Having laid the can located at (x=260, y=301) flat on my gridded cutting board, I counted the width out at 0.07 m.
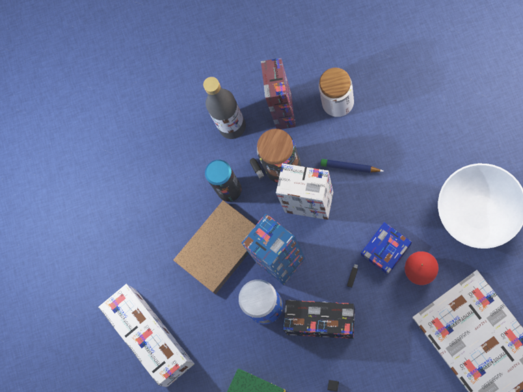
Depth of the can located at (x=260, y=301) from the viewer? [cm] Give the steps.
Physical size ~ 7.0 cm, as given
Opposite edges: (247, 315), (274, 288)
Size in pixels = sqrt((274 - 247)**2 + (315 - 288)**2) = 38 px
Focal length ~ 860 px
Distance from the camera = focal length * physical size / size in pixels = 860 * 7.0 / 38 = 158.4 cm
